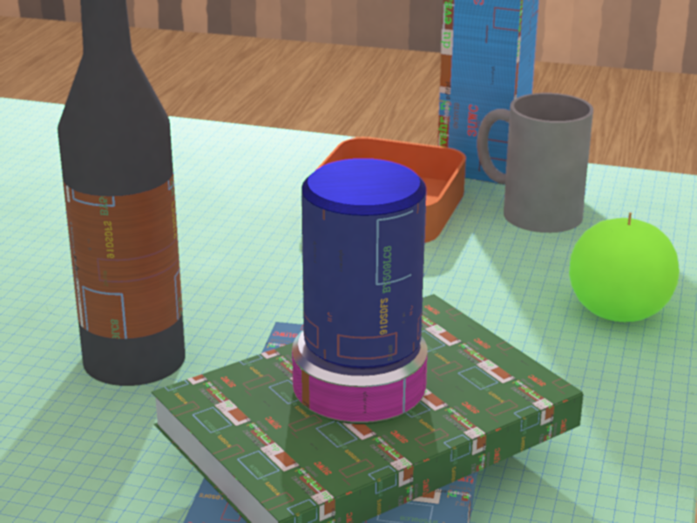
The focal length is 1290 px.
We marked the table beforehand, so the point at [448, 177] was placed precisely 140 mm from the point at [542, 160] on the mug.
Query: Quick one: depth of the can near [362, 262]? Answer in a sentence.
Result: The camera is separated from the can near [362, 262] by 743 mm.
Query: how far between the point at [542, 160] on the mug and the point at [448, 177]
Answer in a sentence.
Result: The straight-line distance between the point at [542, 160] on the mug and the point at [448, 177] is 140 mm.
